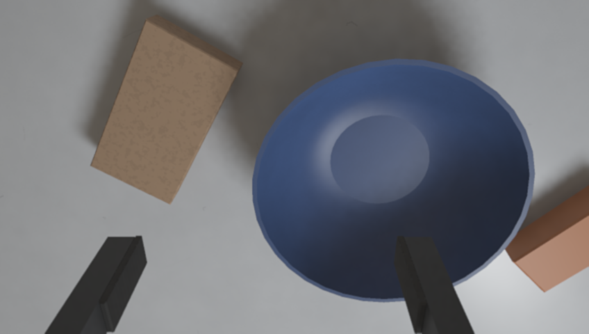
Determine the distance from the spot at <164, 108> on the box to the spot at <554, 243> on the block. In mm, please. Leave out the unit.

287

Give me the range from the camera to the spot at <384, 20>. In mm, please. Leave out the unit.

272

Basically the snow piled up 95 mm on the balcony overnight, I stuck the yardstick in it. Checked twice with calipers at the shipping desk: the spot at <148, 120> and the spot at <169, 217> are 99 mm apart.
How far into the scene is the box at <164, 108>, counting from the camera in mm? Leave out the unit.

303

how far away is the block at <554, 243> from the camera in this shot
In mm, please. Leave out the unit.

330

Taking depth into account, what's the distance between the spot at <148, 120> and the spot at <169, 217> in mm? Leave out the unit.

99

